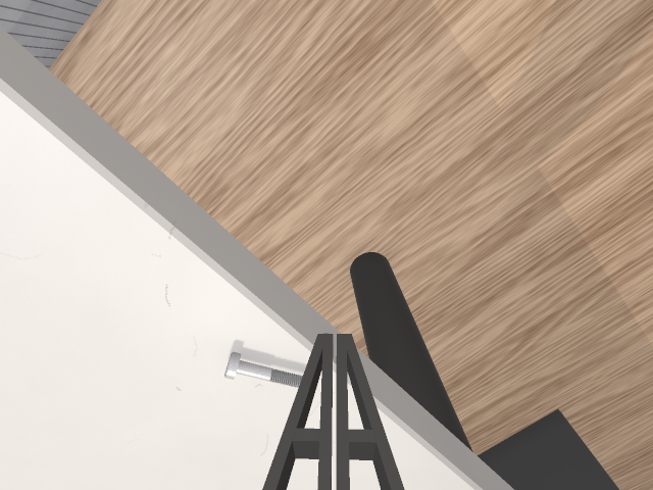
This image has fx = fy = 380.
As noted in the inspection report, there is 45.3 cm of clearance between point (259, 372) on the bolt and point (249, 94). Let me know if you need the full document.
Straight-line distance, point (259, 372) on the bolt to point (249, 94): 45.3 cm.
